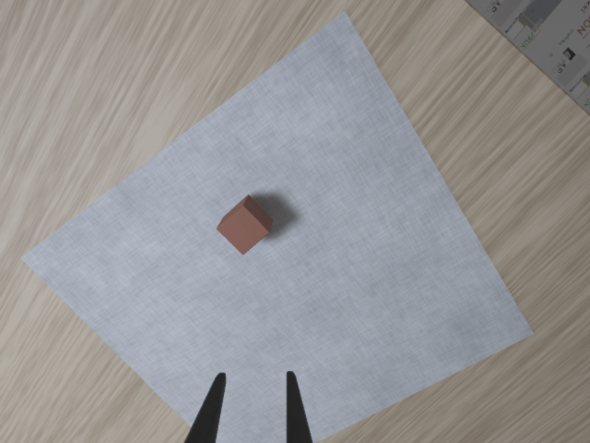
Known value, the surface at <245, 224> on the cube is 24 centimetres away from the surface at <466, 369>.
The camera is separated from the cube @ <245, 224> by 28 centimetres.
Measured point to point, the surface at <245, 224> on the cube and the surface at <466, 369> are 24 centimetres apart.
